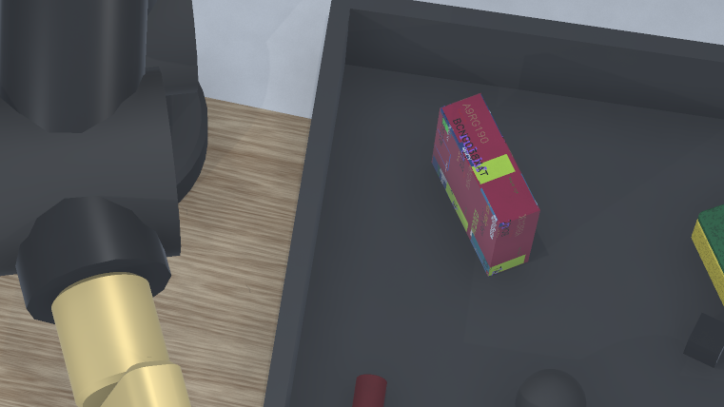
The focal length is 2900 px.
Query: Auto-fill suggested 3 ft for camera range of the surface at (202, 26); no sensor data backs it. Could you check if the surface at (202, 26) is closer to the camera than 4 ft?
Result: no
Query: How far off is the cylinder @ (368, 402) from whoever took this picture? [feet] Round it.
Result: 6 ft
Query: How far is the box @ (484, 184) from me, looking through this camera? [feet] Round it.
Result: 6 ft
